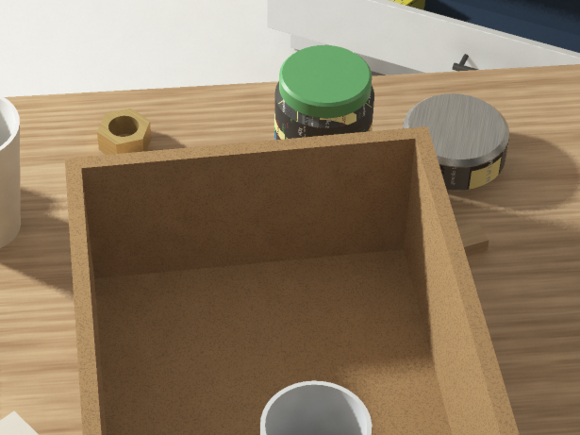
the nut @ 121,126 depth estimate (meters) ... 1.26
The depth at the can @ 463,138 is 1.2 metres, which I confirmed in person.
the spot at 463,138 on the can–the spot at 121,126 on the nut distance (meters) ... 0.28
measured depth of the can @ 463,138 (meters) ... 1.2
